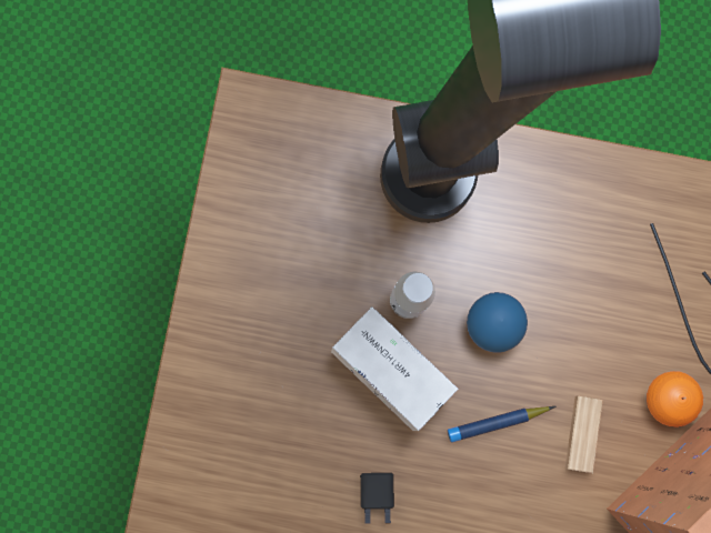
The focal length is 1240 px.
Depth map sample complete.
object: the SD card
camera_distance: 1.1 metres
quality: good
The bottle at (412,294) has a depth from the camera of 1.3 metres.
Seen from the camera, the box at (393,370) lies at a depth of 1.3 metres.
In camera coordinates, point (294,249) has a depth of 1.4 metres.
